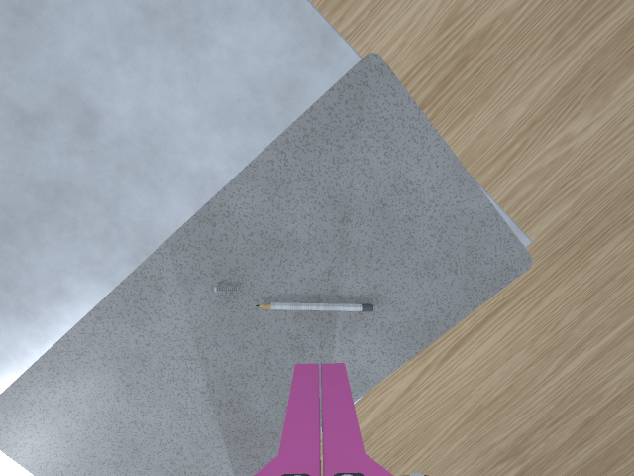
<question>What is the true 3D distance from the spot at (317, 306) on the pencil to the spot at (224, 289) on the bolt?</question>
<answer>9.7 cm.</answer>
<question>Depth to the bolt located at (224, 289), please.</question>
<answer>34.9 cm.</answer>
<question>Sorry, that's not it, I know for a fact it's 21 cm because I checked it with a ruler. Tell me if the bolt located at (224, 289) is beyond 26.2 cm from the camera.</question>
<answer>No.</answer>
